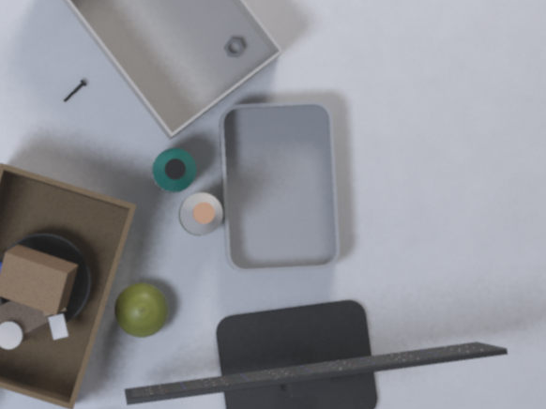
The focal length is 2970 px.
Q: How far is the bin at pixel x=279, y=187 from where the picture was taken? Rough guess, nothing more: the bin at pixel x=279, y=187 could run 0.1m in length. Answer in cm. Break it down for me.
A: True size: about 24.4 cm
Opposite edges: (274, 102), (283, 270)
Size in the image = sqrt((283 - 274)^2 + (270 - 102)^2) = 168 px
Distance from the camera = focal length * true size / size in the image = 2970 * 24.4 / 168 = 431.4 cm
